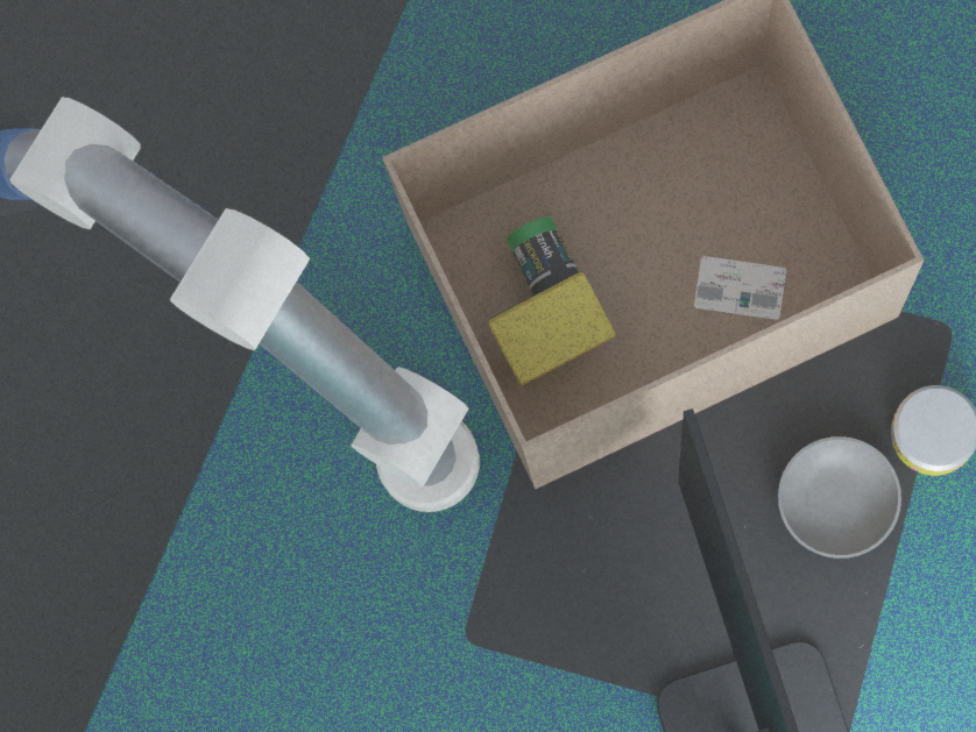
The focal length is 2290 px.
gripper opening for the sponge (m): 0.07
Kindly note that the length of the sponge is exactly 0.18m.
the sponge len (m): 0.18
